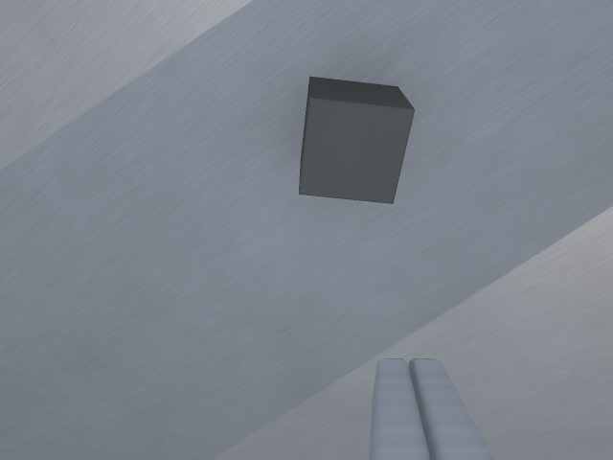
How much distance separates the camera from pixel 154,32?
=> 18 centimetres
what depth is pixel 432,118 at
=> 19.6 centimetres
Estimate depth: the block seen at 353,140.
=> 16.3 centimetres
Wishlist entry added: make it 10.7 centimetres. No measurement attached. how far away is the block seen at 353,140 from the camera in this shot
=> 16.3 centimetres
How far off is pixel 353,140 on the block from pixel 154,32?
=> 9.3 centimetres
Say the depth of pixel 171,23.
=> 17.8 centimetres
